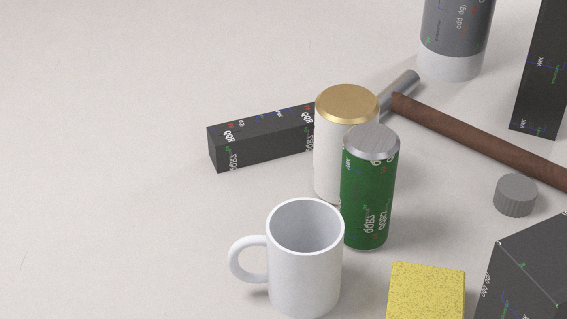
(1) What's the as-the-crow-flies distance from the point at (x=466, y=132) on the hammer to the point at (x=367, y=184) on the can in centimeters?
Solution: 22.5 cm
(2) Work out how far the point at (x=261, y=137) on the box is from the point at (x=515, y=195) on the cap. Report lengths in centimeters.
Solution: 28.2 cm
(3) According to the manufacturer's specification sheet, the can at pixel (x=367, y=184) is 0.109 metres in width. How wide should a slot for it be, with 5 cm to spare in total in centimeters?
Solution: 15.9 cm
